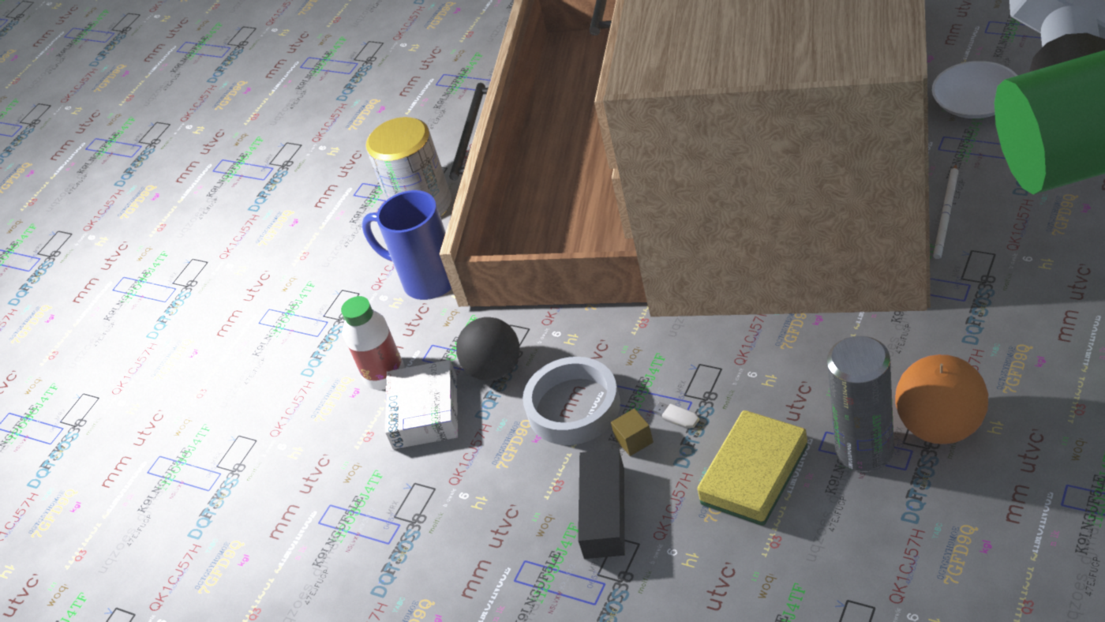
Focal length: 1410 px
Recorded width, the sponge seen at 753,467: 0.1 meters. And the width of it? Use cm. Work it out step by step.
Real size = 10.0 cm, as given
Answer: 10.0 cm
